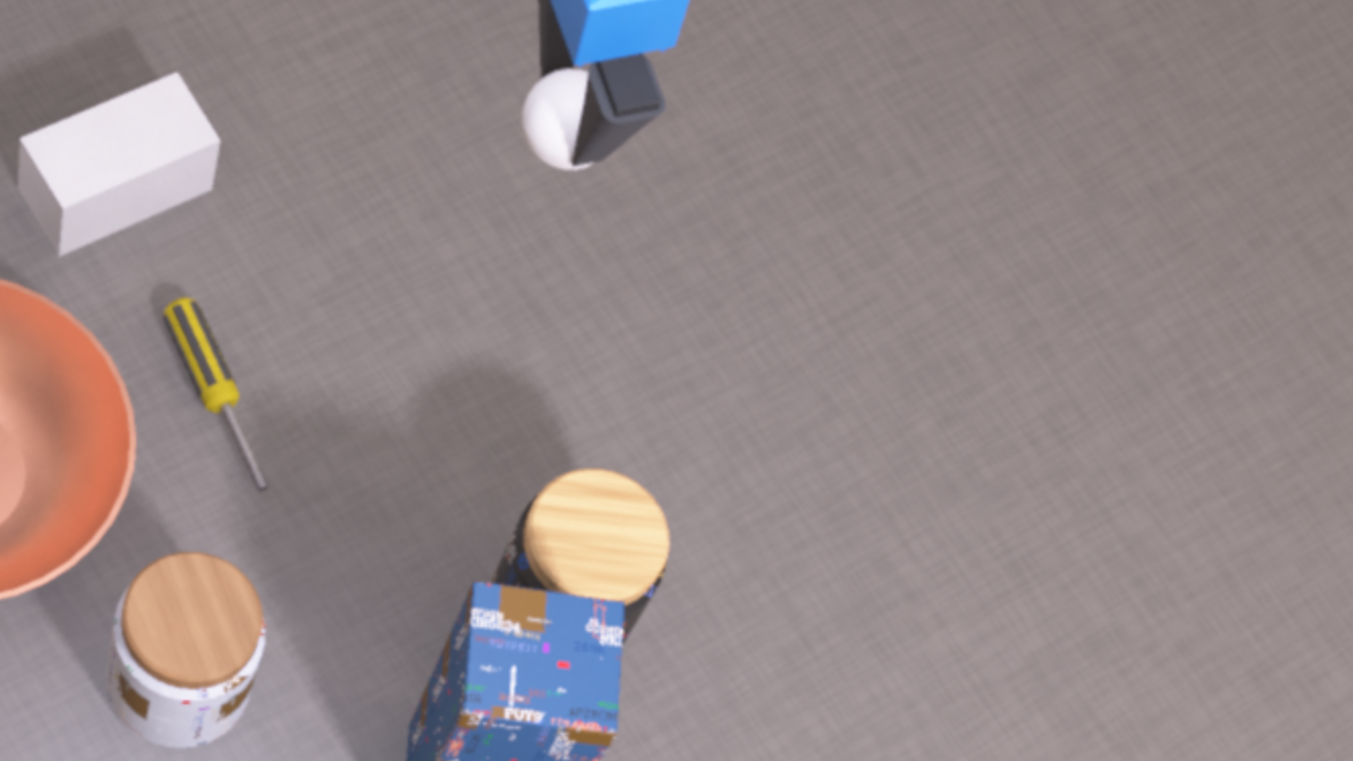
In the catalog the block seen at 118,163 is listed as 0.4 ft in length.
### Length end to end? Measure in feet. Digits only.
0.4

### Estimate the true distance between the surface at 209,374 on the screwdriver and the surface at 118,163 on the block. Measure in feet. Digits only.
0.5

